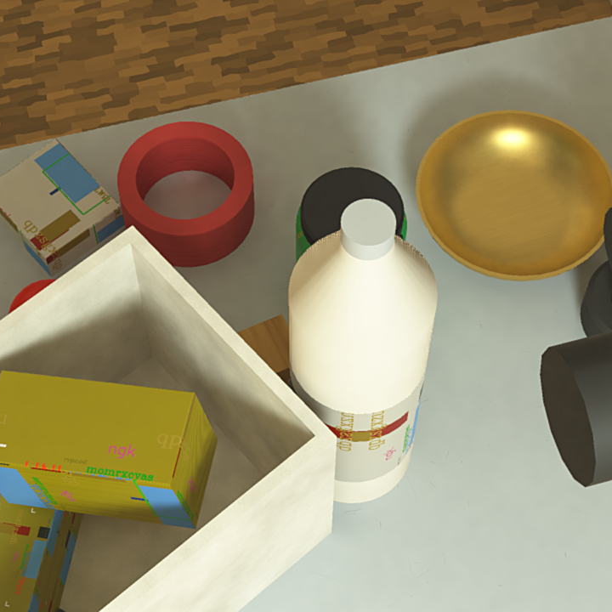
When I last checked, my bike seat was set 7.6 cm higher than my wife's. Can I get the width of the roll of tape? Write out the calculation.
Distance from the camera ~ 112.6 cm
Edges: (119, 197), (254, 191)
Span in the image = sqrt((254 - 119)**2 + (197 - 191)**2) = 135 px
Focal length ~ 1480 px
True span = distance from the camera * span in the image / focal length = 112.6 * 135 / 1480 = 10.3 cm
